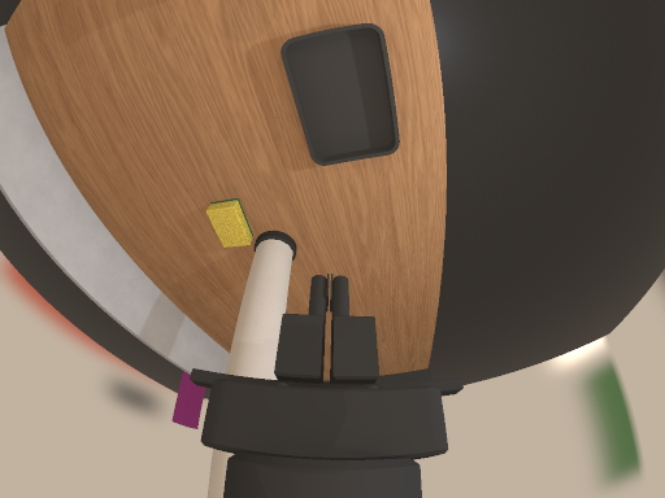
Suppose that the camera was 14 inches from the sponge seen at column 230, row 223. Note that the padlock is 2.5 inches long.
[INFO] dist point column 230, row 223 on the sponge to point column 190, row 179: 3.4 inches.
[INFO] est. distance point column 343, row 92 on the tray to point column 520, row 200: 39.5 inches.
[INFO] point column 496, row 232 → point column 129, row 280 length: 50.6 inches.
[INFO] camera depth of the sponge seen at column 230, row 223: 14 inches.
